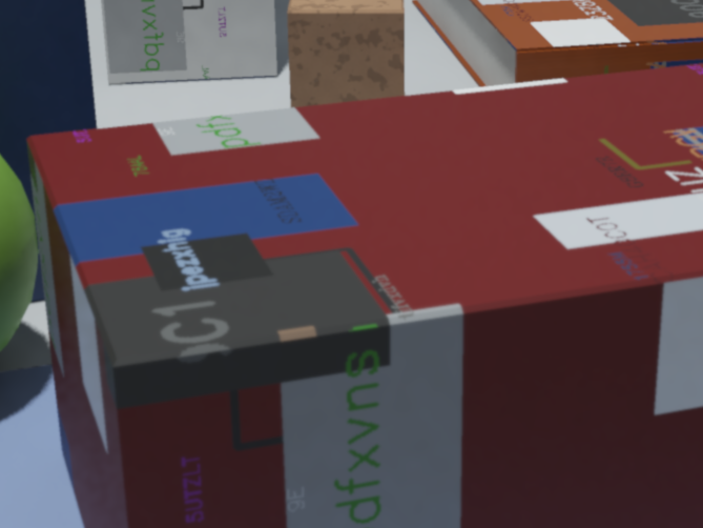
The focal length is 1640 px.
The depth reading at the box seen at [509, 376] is 25.4 cm.
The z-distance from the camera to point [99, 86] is 57.1 cm.
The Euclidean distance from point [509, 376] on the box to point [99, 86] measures 34.4 cm.
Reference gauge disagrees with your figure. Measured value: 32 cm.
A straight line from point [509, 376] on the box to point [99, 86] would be 32 cm long.
